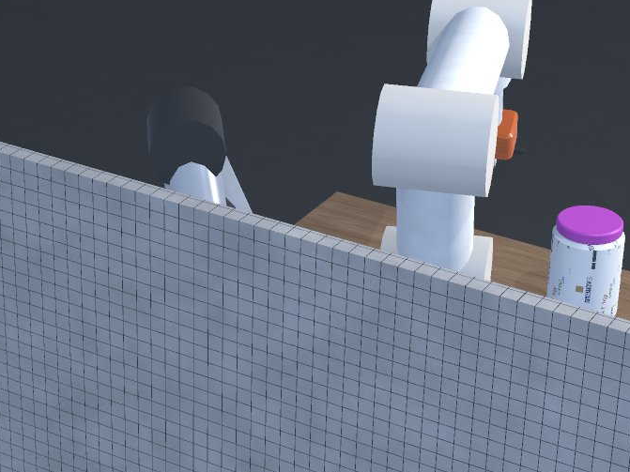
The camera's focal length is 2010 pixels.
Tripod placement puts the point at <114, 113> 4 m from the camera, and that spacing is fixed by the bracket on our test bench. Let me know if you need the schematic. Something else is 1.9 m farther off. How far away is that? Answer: 5.9 m
